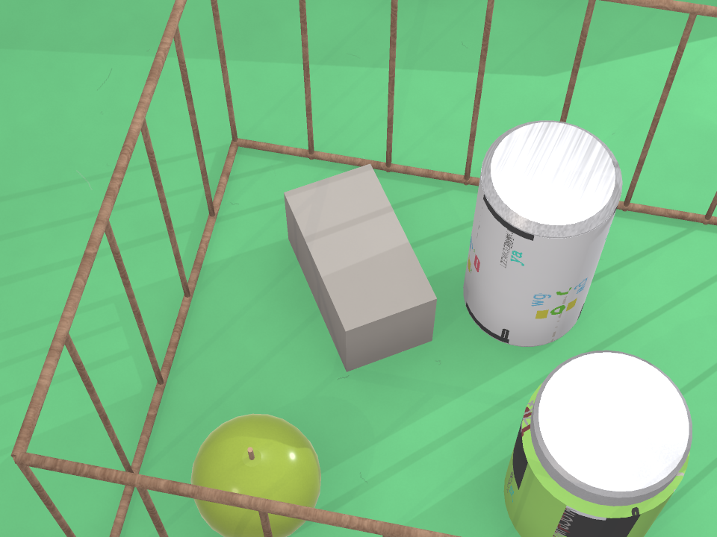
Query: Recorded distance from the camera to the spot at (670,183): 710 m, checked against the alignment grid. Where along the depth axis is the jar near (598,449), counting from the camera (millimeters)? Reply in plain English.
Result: Depth: 519 mm.
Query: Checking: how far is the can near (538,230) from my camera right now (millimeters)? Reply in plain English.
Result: Looks like 554 mm.
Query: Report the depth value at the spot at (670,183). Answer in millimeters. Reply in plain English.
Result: About 710 mm, going by the photo. Is 710 m a typo?
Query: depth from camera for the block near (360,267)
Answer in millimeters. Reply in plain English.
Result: 626 mm.
